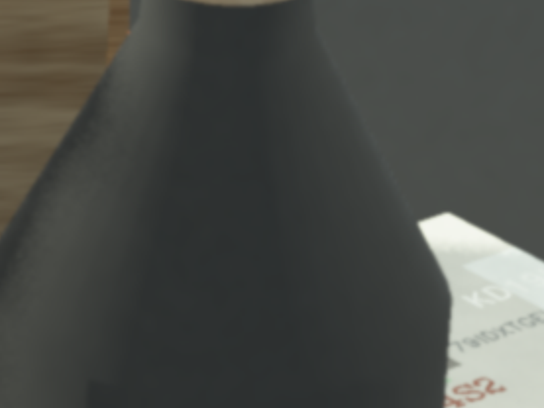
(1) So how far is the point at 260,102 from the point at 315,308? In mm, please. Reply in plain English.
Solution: Roughly 38 mm.
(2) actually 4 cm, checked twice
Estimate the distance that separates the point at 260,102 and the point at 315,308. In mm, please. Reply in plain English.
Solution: 40 mm
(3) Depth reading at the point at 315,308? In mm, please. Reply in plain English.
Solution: The depth is 707 mm.
